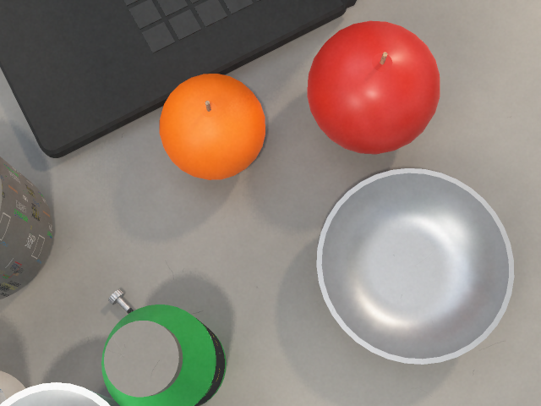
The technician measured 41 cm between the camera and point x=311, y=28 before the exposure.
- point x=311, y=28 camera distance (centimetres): 41
